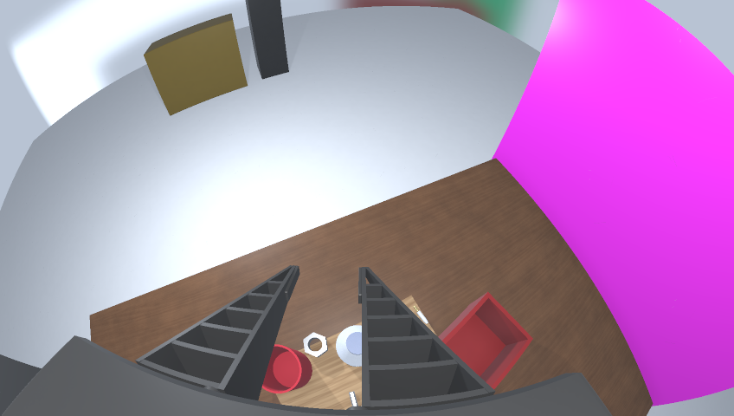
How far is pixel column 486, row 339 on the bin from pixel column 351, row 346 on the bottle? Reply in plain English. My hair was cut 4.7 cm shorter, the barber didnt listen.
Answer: The distance is about 28.5 cm.
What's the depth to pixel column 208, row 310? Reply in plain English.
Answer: It's roughly 43.4 cm from the lens.
